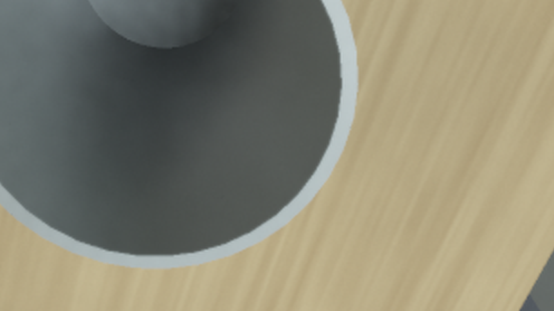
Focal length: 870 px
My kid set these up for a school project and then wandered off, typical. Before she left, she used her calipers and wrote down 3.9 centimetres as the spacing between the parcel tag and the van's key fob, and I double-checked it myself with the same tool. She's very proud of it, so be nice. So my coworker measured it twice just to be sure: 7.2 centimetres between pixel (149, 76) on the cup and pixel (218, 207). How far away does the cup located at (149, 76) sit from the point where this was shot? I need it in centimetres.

Depth: 25.4 centimetres.

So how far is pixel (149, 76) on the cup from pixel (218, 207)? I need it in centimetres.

It's 7.2 centimetres, as stated.

